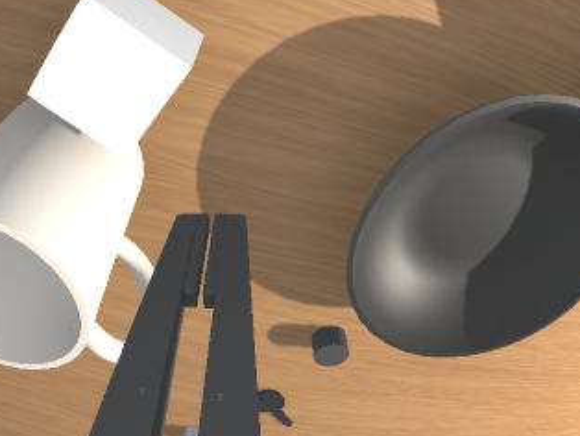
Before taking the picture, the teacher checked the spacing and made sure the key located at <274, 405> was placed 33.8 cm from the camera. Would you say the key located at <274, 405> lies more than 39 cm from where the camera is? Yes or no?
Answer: No.
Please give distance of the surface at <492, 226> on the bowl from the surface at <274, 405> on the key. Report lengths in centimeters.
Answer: 19.4 cm.
